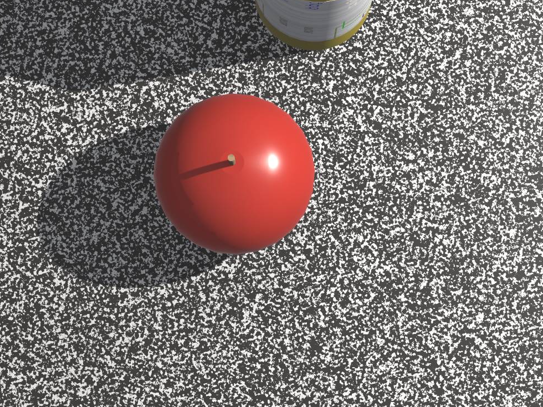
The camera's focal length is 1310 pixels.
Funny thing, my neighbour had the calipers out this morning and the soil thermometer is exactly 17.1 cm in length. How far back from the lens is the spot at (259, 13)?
The z-distance from the camera to the spot at (259, 13) is 53.5 cm.
